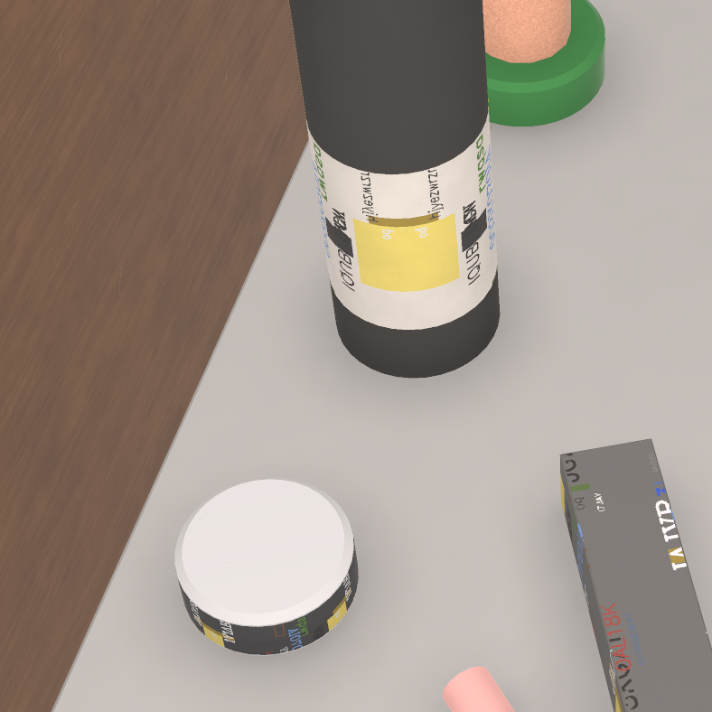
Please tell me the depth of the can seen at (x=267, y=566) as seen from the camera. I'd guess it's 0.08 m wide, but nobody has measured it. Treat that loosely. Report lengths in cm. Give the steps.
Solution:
Actual size ≈ 8.3 cm
Edges: (181, 588), (354, 544)
Apparent size = √((354 − 181)² + (588 − 544)²) = 179 px
Focal length ≈ 2240 px
Depth = focal length × actual size ÷ apparent size = 2240 × 8.3 ÷ 179 = 103.9 cm
